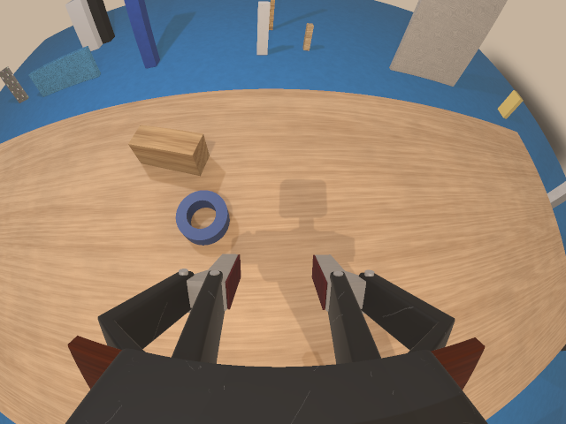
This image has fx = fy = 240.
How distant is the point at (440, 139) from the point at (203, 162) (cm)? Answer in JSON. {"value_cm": 38.6}
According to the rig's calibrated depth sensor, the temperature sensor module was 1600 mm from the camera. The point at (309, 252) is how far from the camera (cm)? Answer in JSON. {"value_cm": 25.4}
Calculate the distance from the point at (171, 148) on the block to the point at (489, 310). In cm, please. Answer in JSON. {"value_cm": 46.7}
